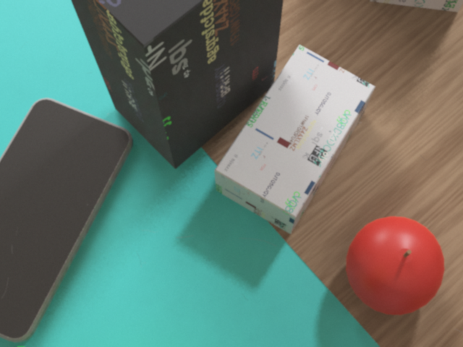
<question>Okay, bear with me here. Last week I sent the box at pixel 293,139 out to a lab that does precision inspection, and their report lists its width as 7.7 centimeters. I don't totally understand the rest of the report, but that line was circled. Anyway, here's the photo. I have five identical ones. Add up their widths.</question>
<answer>38.5 centimeters</answer>
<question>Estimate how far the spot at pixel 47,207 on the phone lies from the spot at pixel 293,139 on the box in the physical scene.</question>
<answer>21.1 centimeters</answer>
